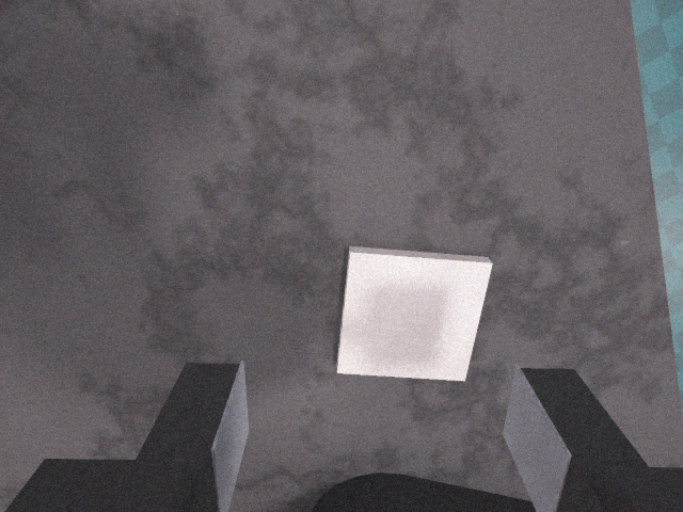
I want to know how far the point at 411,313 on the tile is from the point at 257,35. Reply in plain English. Measured in 3D, the distance from the point at 411,313 on the tile to the point at 257,35 is 3.8 inches.
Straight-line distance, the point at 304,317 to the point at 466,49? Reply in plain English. Straight-line distance, the point at 304,317 to the point at 466,49: 3.9 inches.
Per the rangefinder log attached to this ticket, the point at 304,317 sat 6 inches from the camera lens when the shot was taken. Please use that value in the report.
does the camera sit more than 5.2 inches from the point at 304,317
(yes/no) Yes
